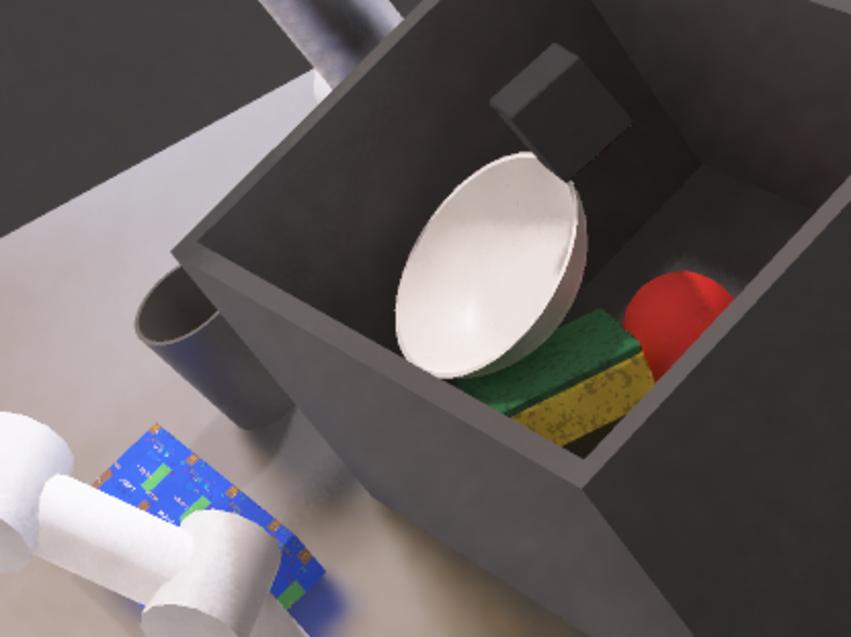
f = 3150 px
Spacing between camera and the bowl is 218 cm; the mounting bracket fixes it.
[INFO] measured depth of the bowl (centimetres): 218
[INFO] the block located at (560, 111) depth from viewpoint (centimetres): 206
